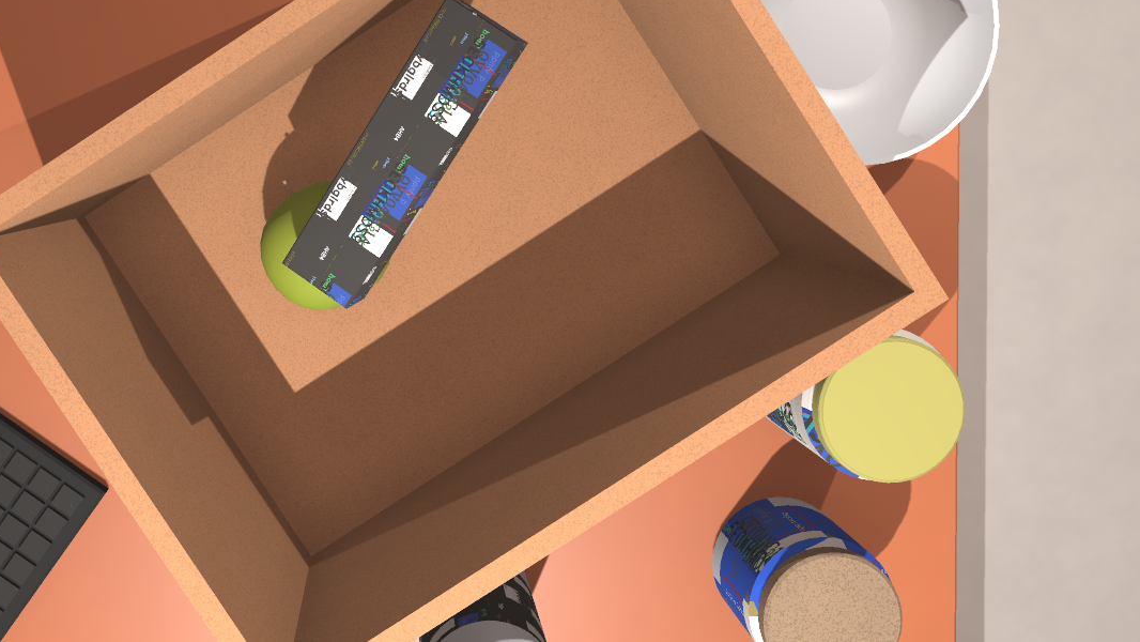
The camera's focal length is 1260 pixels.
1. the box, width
My estimate is 5 cm.
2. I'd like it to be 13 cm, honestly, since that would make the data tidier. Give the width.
Around 5 cm across.
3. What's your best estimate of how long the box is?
18 cm.
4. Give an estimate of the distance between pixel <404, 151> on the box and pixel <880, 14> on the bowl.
It comes to 35.6 cm.
